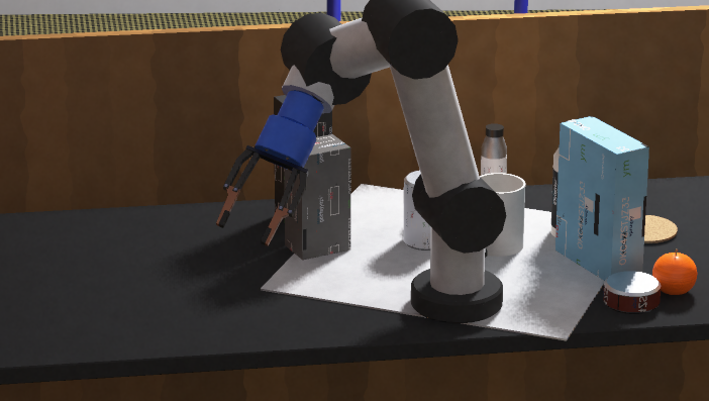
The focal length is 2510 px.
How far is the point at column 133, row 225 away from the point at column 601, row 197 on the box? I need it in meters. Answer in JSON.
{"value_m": 0.77}
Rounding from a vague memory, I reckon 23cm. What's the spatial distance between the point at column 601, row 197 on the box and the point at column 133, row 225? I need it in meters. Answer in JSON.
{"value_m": 0.77}
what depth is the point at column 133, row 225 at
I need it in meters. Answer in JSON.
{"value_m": 4.03}
